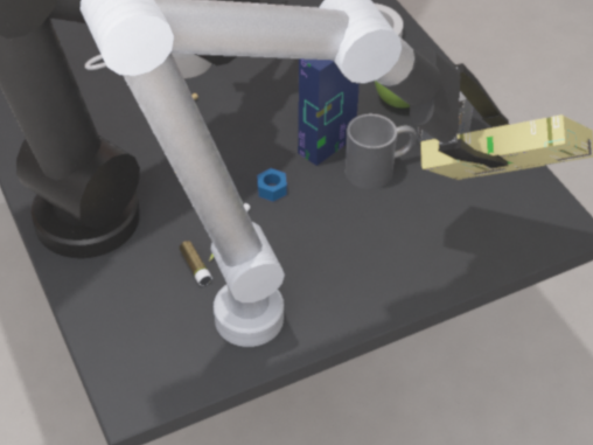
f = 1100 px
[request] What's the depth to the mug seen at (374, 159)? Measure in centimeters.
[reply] 149 cm
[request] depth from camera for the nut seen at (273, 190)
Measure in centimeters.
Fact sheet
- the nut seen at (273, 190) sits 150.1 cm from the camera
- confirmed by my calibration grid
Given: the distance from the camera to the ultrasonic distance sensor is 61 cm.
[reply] 150.1 cm
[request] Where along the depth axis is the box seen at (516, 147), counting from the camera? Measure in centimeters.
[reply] 128.7 cm
